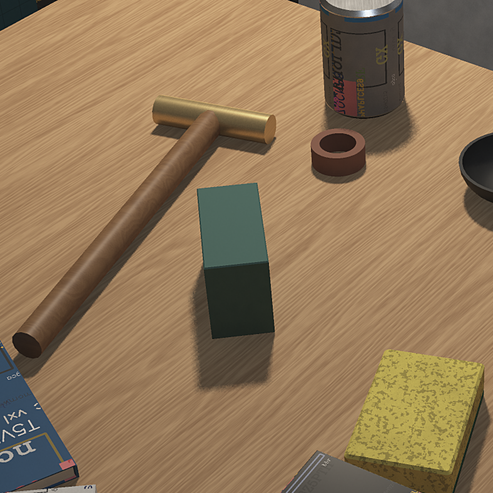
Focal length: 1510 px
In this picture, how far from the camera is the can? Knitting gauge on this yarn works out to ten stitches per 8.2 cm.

The can sits about 133.2 cm away.

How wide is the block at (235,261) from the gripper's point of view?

I'd put it at 4.6 cm.

